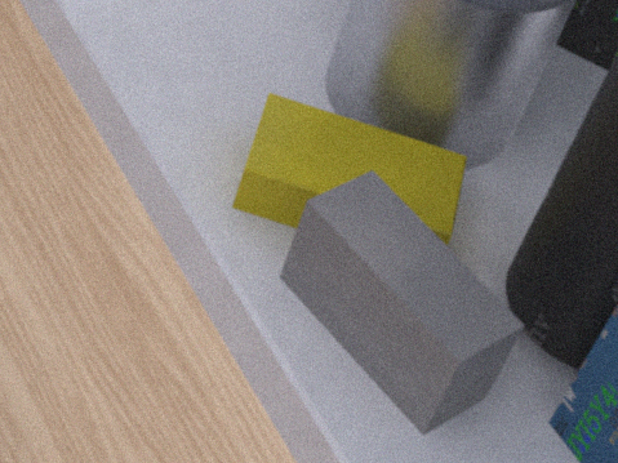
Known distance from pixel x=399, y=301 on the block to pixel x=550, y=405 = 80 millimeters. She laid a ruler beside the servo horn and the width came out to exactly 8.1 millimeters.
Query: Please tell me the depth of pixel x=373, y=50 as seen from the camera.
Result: The depth is 684 millimeters.
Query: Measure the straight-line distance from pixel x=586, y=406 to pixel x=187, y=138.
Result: It comes to 187 millimeters.
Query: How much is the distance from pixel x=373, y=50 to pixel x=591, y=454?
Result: I get 176 millimeters.
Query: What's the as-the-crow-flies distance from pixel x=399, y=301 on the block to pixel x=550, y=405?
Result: You said it's 80 millimeters.
